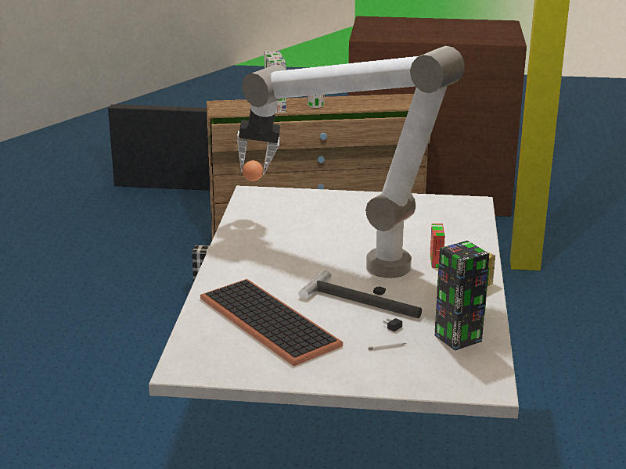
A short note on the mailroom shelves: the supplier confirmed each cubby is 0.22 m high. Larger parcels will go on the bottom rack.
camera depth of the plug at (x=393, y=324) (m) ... 2.27
